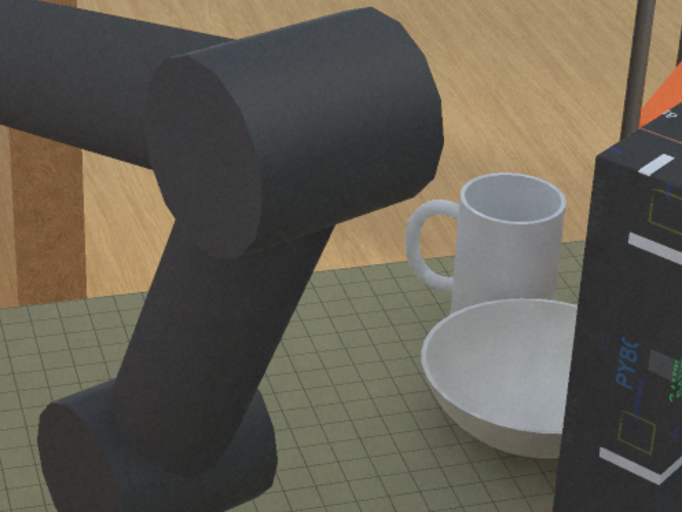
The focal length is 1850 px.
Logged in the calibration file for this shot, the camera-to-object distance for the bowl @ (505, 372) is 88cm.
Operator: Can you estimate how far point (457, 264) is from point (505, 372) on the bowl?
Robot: approx. 6cm
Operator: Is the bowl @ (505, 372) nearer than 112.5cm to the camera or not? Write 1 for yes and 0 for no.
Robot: 1
